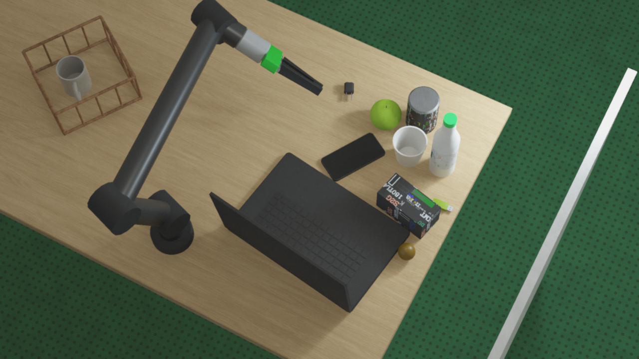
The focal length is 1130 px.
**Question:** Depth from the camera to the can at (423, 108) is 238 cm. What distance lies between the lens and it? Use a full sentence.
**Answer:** The can at (423, 108) has a depth from the camera of 238 cm.

